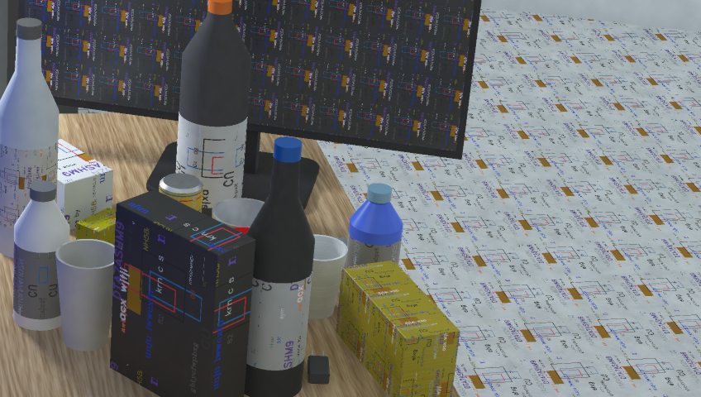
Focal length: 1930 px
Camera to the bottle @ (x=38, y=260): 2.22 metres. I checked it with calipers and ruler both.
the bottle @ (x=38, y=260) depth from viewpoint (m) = 2.22
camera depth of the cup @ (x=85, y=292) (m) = 2.19
